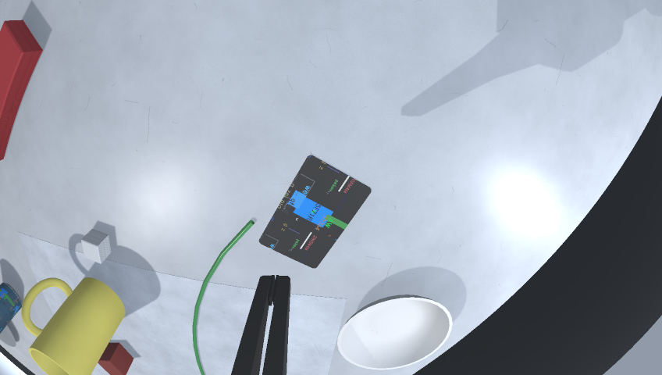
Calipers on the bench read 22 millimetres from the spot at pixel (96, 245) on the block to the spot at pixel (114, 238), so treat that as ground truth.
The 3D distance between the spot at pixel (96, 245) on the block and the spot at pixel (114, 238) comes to 22 millimetres.
